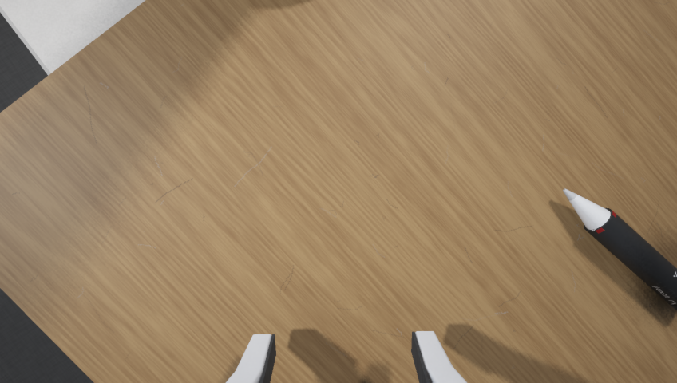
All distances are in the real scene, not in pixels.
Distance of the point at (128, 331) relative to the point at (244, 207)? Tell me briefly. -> About 2.7 in.
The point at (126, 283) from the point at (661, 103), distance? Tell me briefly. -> I'd say 10.6 in.
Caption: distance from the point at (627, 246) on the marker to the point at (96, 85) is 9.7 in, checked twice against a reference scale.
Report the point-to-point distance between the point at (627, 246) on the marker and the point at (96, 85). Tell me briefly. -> Using the given value, 9.7 in.
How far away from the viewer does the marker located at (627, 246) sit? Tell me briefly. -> 7.2 in.
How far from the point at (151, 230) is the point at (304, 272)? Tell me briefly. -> I get 2.7 in.
